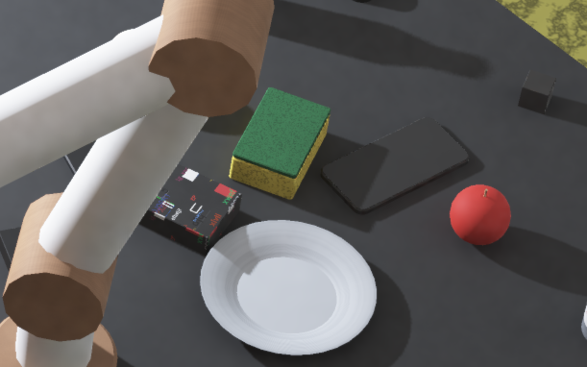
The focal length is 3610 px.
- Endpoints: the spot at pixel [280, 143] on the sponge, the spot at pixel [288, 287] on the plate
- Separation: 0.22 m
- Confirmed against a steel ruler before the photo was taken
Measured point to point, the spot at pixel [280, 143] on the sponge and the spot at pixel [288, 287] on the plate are 0.22 m apart.
